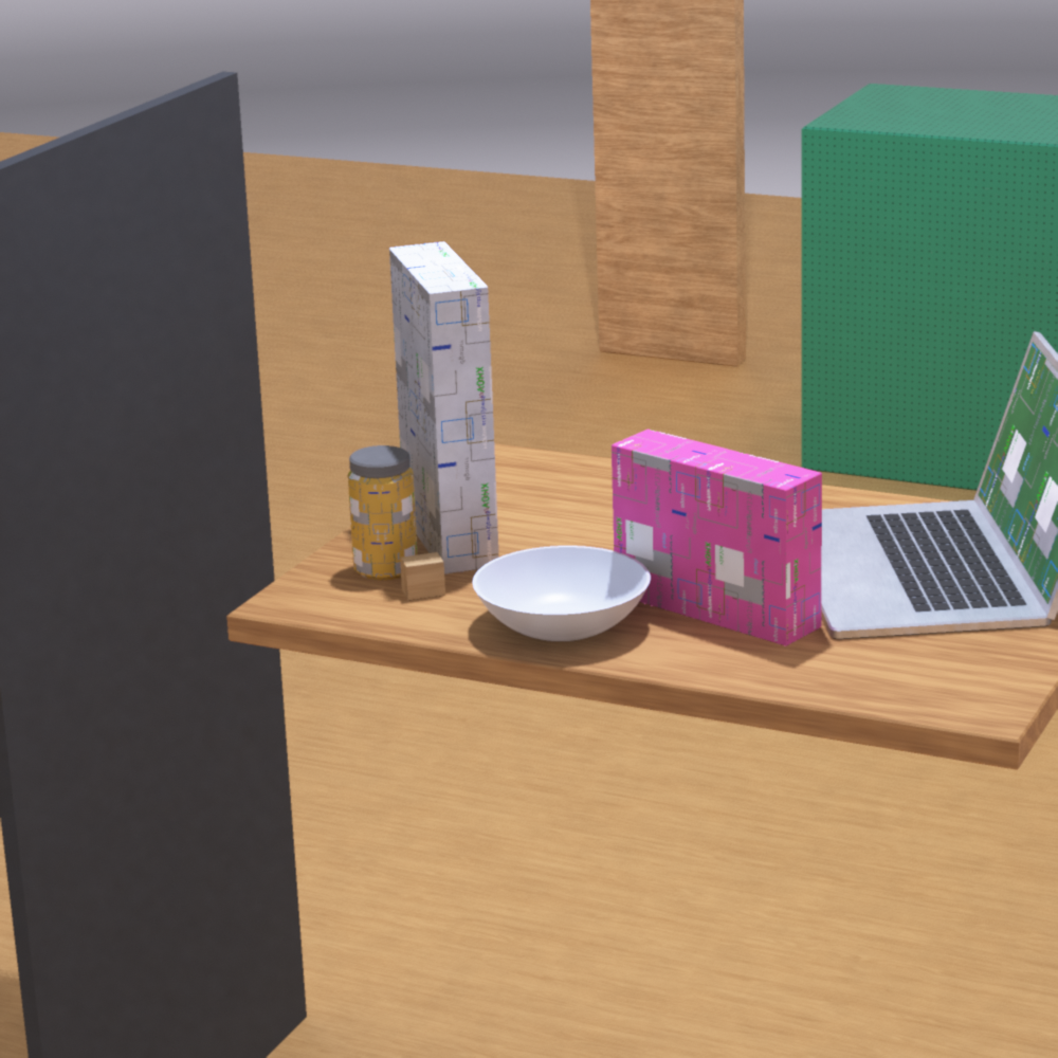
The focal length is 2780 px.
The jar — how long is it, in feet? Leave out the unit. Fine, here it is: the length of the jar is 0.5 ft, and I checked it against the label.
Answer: 0.5
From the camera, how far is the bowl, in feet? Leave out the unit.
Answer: 10.2
